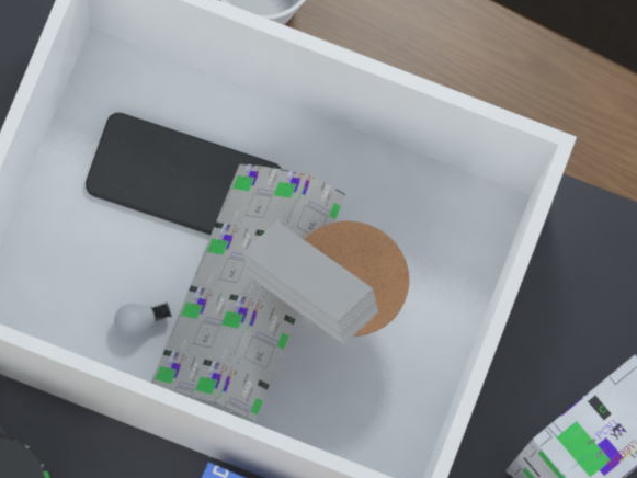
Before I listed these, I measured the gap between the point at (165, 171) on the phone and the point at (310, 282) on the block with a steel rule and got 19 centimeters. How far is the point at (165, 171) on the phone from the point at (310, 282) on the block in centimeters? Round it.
19 centimeters

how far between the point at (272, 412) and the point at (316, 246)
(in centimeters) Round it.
13 centimeters

